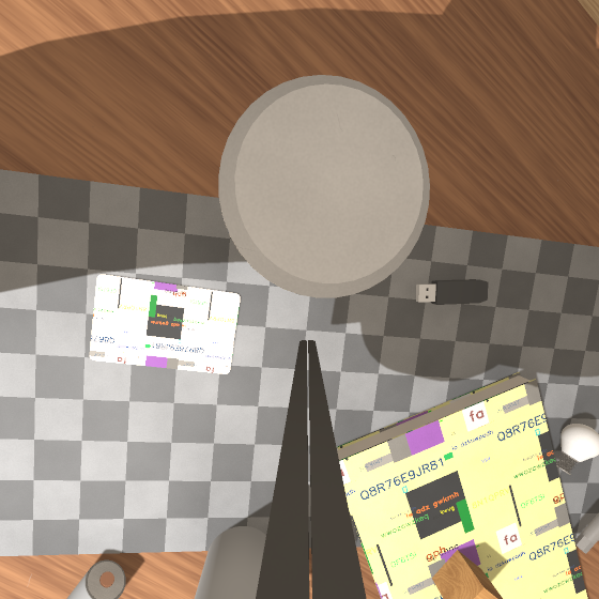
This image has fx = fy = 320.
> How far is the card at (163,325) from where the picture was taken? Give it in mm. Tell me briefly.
It's roughly 203 millimetres from the lens.
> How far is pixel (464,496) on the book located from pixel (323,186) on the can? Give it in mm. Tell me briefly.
~256 millimetres
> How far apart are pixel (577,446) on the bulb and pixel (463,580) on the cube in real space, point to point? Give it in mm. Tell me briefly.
About 125 millimetres.
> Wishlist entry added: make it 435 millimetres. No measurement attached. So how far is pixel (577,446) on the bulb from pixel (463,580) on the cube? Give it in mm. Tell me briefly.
The distance is about 125 millimetres.
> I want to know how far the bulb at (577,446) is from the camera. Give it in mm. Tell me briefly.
Around 237 millimetres.
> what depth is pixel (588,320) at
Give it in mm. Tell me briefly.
Approximately 246 millimetres.
